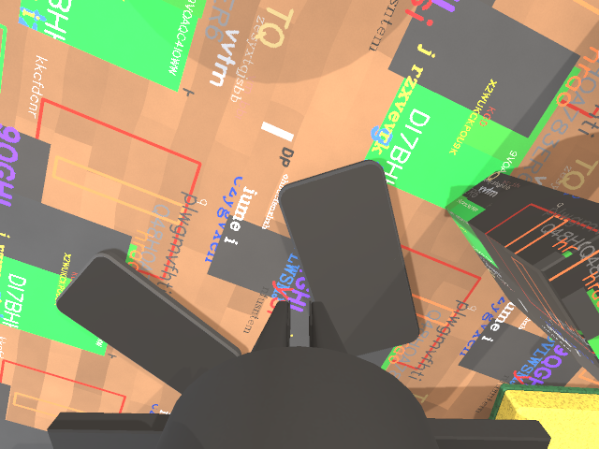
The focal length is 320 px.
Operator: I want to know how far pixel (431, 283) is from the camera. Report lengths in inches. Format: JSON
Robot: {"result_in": 10}
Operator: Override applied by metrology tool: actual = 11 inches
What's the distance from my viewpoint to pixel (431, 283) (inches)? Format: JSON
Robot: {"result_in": 11}
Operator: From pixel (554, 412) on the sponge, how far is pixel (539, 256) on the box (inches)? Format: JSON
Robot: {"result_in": 9}
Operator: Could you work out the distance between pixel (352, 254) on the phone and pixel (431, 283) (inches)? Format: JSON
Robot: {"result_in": 3.1}
